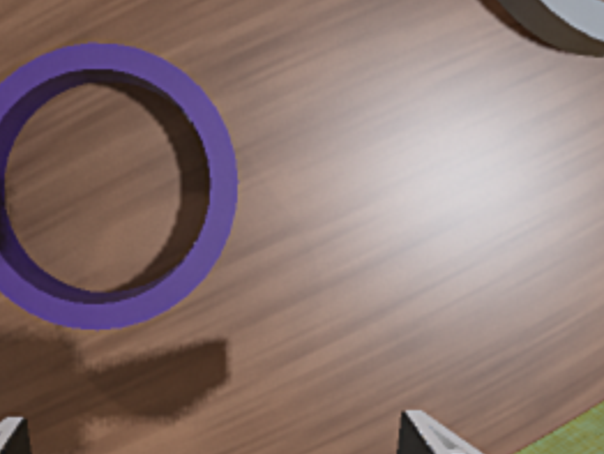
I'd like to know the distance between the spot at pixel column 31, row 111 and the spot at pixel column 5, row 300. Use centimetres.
~7 cm.
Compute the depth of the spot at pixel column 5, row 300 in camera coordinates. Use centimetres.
~20.8 cm.
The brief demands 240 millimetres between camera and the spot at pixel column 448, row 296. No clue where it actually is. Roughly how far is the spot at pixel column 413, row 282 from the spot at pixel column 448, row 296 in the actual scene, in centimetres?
~1.5 cm.
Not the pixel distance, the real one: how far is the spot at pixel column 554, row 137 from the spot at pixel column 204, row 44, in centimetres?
~13.8 cm.
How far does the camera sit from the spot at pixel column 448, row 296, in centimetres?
~22.9 cm.
